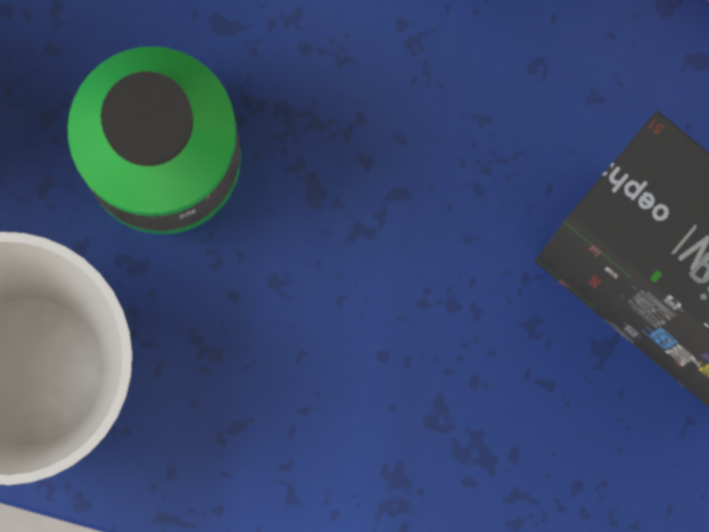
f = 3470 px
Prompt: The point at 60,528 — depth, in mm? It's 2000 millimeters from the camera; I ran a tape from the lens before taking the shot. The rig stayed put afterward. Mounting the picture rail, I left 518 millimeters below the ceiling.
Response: 2000 millimeters

